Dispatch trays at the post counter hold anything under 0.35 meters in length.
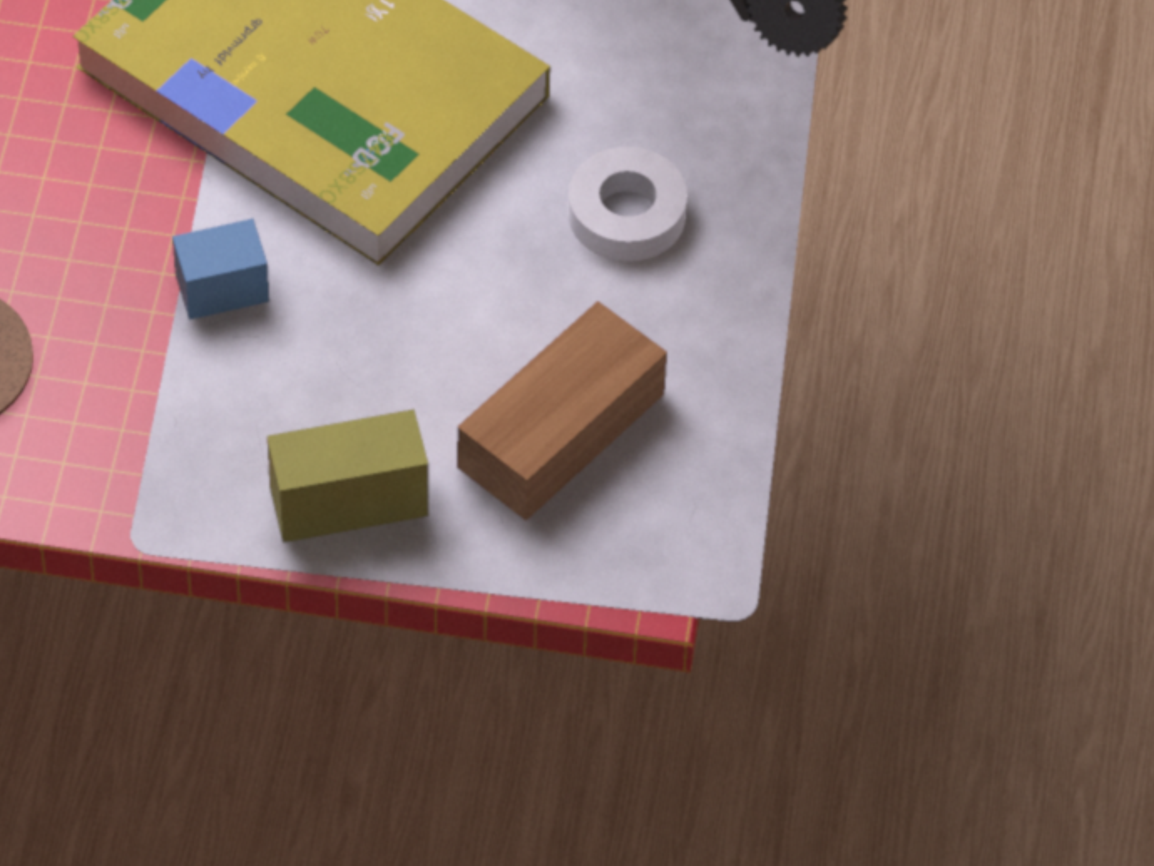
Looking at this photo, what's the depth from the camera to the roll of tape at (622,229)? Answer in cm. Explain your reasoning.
Physical size ≈ 6.4 cm
Opposite edges: (569, 203), (684, 203)
Apparent size = 684 − 569 = 115 px
Focal length ≈ 4860 px
Distance from the camera = focal length × physical size ÷ apparent size = 4860 × 6.4 ÷ 115 = 270.5 cm
